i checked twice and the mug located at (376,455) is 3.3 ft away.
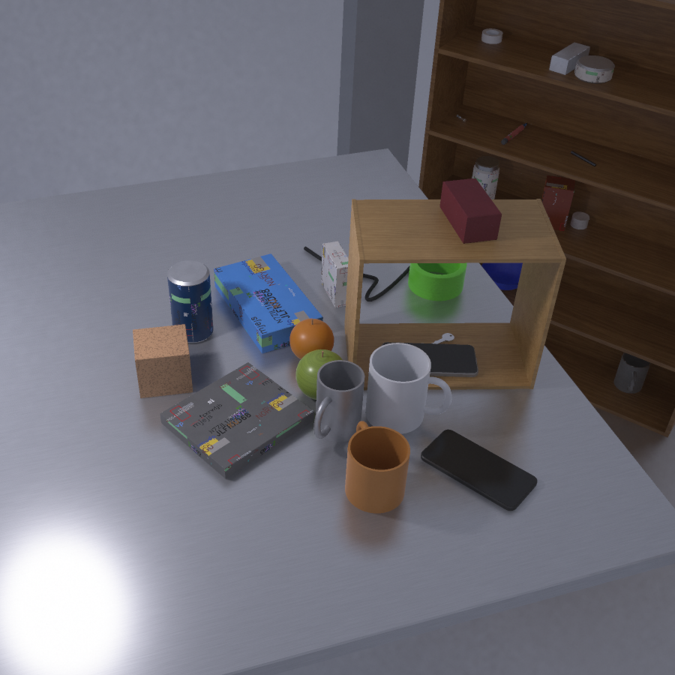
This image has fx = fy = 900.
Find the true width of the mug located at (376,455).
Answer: 0.2 ft
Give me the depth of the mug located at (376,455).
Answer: 3.3 ft
